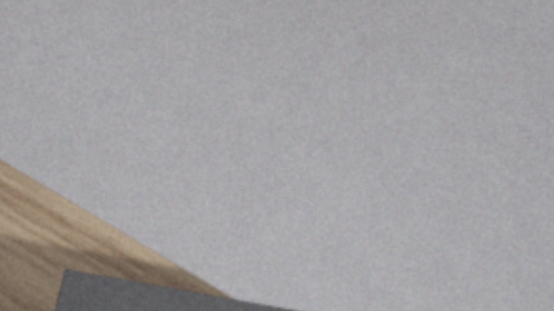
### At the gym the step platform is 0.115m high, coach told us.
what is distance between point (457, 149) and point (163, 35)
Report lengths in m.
About 0.648m

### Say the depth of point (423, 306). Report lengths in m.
About 1.343m

